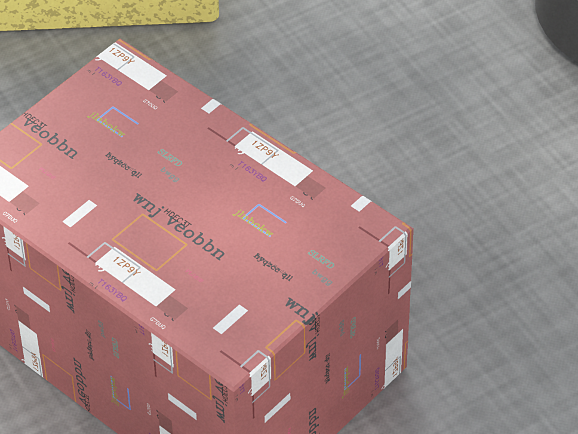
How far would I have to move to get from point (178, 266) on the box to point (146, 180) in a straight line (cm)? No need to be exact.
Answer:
roughly 3 centimetres
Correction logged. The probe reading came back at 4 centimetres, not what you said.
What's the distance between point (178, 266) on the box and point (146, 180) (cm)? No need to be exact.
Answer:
4 centimetres
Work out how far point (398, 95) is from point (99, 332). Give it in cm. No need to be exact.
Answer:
roughly 20 centimetres
